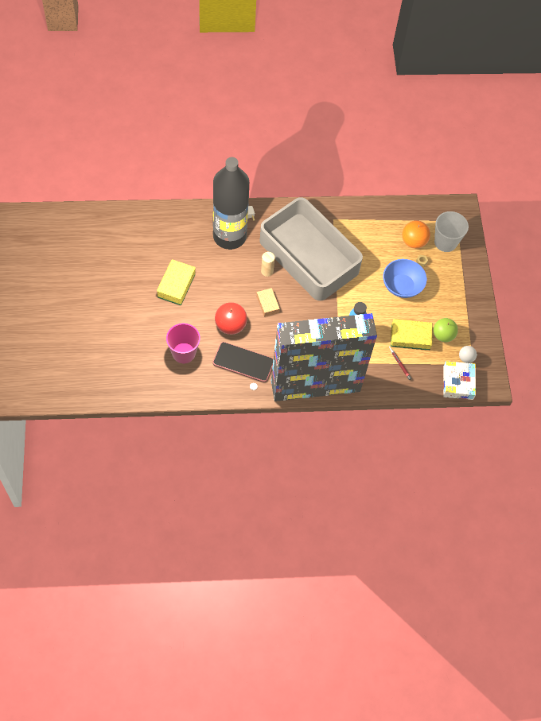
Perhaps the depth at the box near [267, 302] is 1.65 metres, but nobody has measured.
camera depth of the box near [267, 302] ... 2.66 metres
